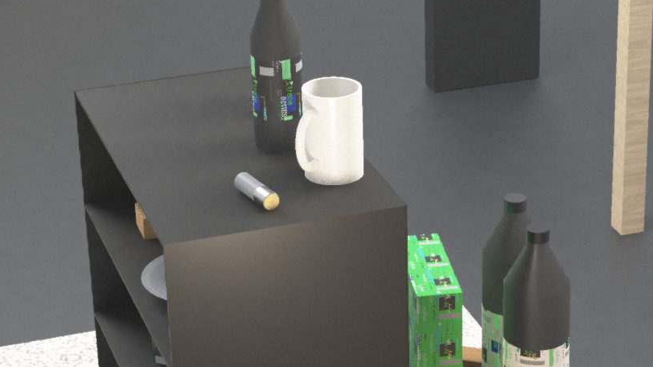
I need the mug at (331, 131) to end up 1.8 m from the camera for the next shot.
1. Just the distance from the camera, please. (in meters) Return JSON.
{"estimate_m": 2.2}
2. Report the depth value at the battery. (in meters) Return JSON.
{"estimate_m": 2.2}
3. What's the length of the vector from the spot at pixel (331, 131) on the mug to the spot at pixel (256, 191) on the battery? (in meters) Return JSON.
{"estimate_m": 0.1}
